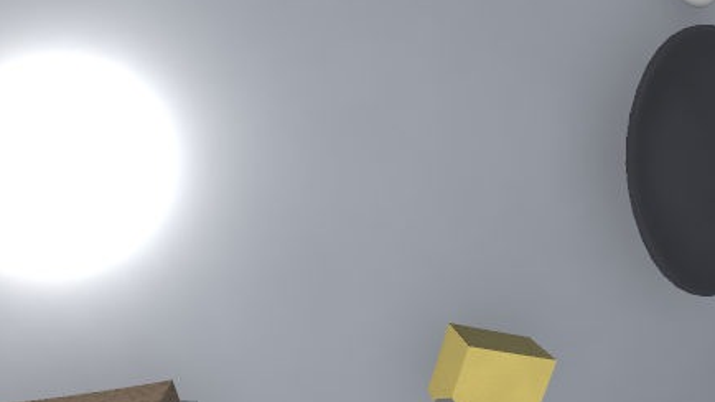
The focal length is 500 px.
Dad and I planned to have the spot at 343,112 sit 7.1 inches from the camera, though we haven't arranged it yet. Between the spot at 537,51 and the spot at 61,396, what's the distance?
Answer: 11.9 inches.
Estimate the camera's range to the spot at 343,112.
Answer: 8.7 inches.
